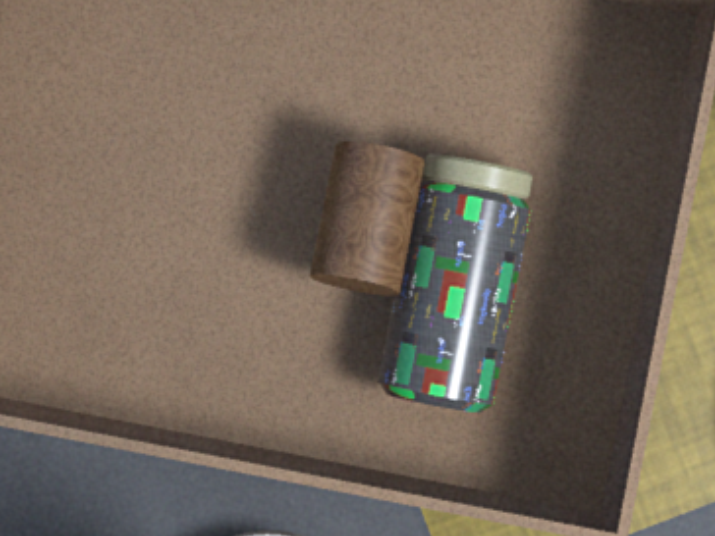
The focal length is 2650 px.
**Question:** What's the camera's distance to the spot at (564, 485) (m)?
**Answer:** 1.5 m

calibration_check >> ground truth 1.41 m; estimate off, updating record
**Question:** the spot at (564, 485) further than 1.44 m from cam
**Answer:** no

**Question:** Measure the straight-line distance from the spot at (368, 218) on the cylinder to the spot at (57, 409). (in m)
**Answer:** 0.2 m

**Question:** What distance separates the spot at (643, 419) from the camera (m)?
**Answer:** 1.3 m

